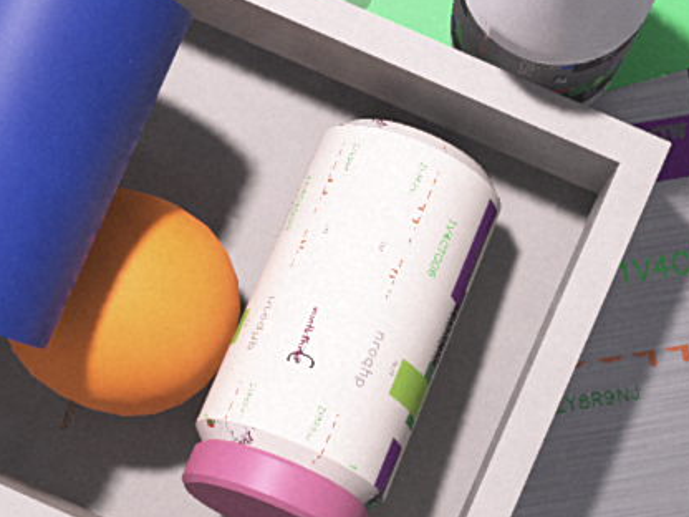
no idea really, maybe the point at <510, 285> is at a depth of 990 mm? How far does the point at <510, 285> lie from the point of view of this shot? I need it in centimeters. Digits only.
78.2
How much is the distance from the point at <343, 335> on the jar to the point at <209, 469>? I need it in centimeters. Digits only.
6
